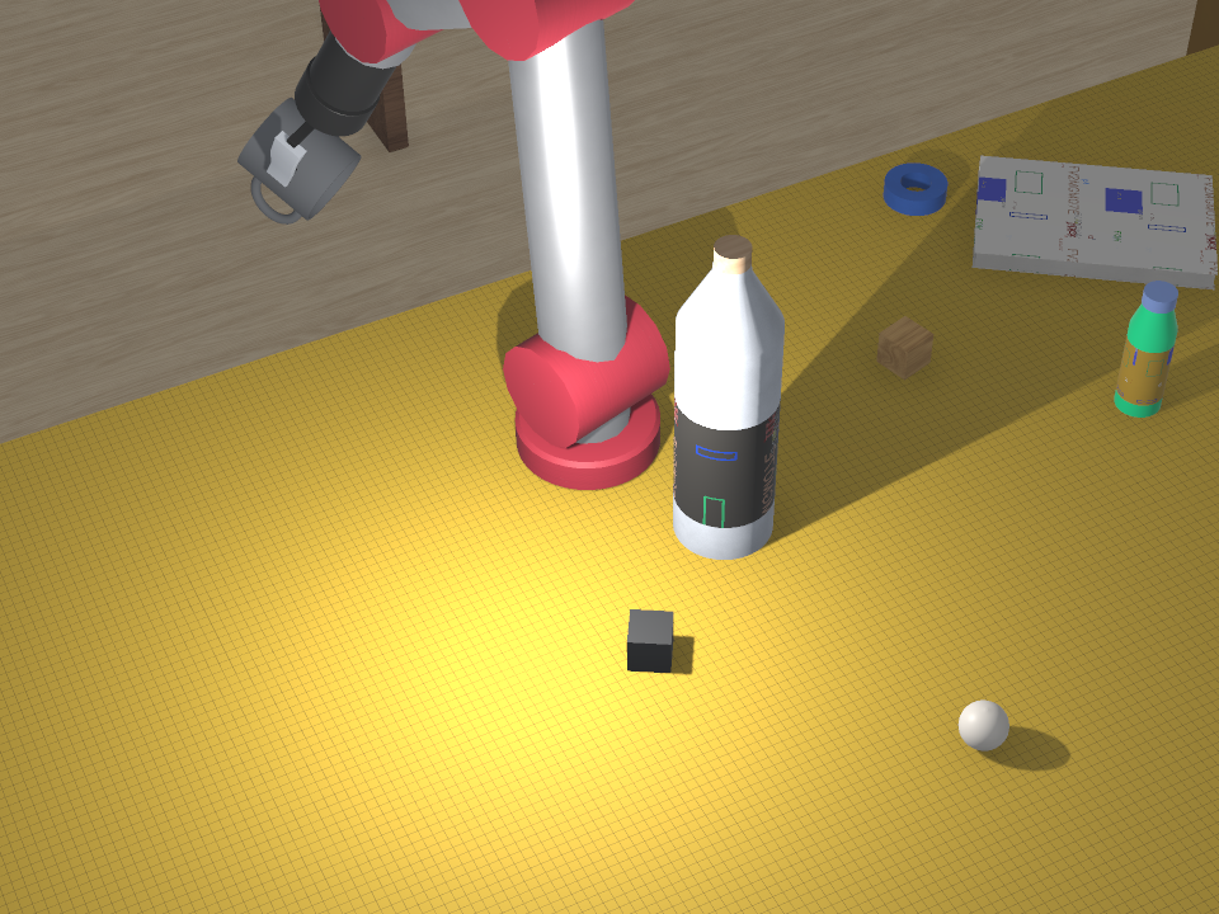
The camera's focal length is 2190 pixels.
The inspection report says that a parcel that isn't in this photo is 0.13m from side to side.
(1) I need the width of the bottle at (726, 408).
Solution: The bottle at (726, 408): about 0.09m.
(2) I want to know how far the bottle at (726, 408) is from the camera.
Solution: 1.77m or so.
